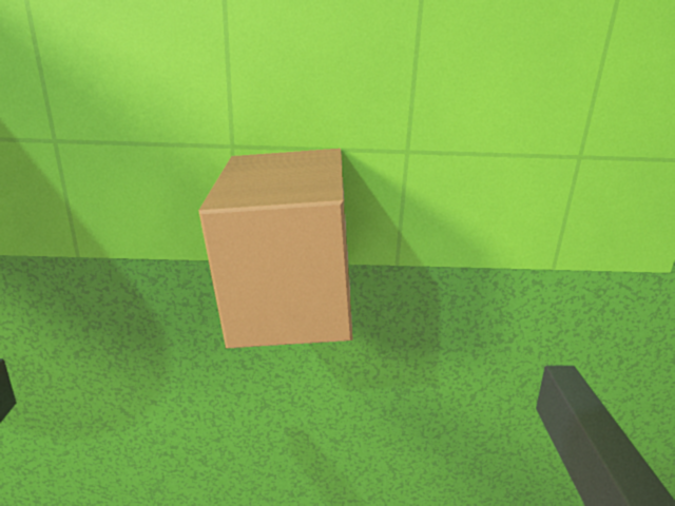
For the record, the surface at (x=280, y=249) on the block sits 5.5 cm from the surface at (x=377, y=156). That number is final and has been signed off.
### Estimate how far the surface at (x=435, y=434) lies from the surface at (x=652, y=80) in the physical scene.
15 cm

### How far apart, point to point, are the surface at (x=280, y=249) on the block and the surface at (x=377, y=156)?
5.5 cm

